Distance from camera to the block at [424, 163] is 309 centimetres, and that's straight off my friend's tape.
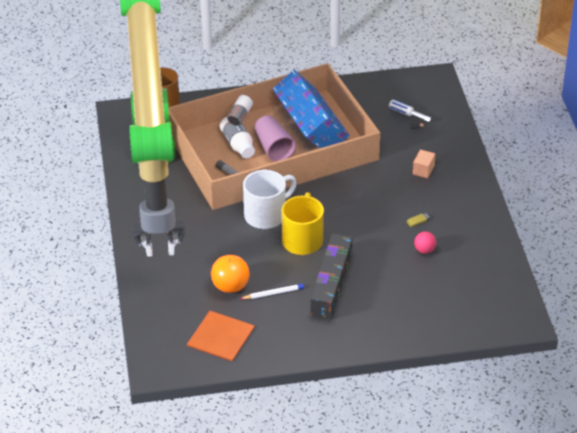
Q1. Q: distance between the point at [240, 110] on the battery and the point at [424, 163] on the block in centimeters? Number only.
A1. 37

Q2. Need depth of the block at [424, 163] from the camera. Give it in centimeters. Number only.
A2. 309

